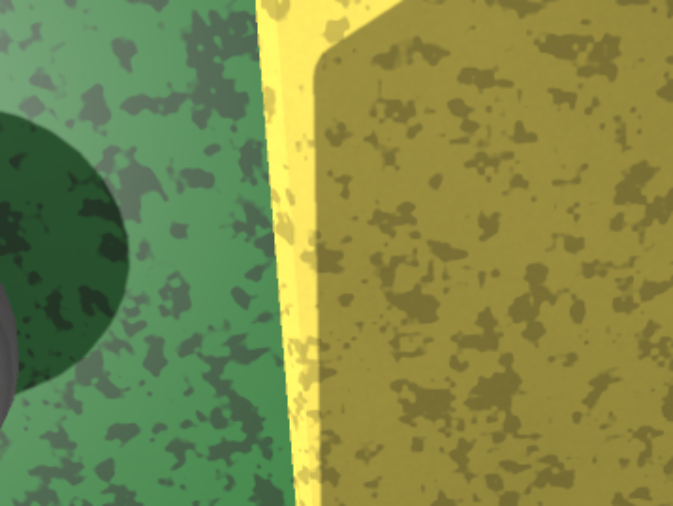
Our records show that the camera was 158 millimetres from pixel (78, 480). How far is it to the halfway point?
It works out to 79 millimetres.
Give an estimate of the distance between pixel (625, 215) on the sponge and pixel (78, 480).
88 millimetres
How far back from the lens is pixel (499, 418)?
125 millimetres from the camera.
